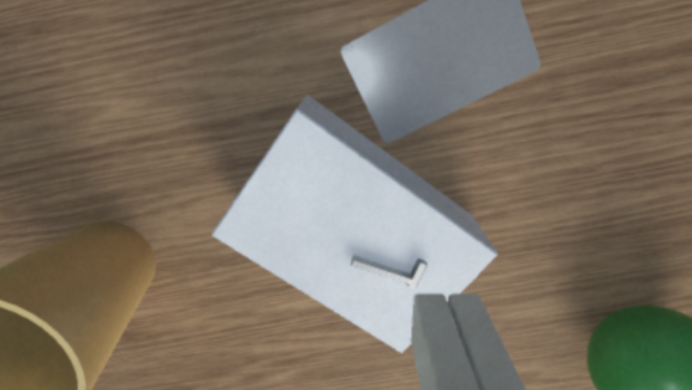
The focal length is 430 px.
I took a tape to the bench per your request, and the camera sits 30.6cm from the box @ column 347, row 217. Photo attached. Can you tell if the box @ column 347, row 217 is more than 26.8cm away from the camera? Yes
